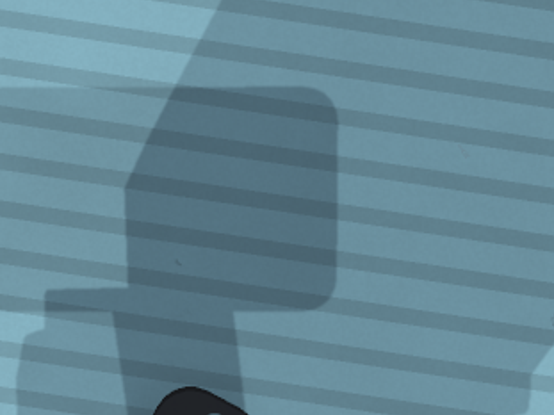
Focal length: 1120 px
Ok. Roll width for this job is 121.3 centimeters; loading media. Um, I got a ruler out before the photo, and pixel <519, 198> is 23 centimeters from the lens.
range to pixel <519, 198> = 23 centimeters
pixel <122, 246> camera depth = 22 centimeters
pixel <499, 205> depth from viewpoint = 23 centimeters
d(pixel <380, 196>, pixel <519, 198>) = 2.7 centimeters
